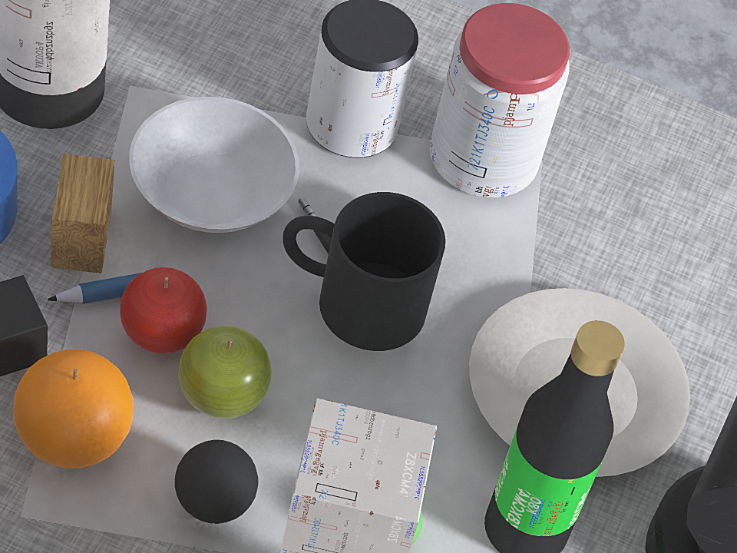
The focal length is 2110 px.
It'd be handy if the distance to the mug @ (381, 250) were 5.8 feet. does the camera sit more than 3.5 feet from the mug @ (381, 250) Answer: Yes.
